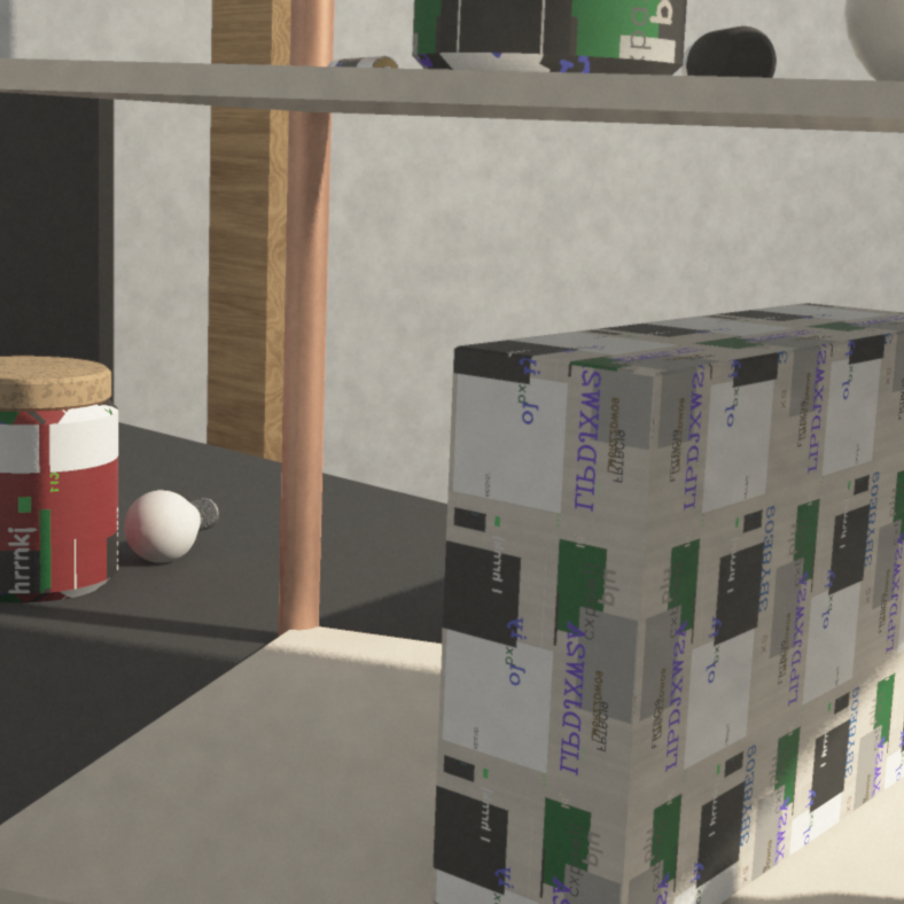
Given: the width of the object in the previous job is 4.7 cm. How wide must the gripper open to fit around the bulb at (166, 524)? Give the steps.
Depth ~ 82.3 cm
Edge pixels: (135, 551), (187, 501)
Size in pixels = sqrt((187 - 135)**2 + (551 - 501)**2) = 72 px
Focal length ~ 1630 px
Real size = depth * size in pixels / focal length = 82.3 * 72 / 1630 = 3.6 cm
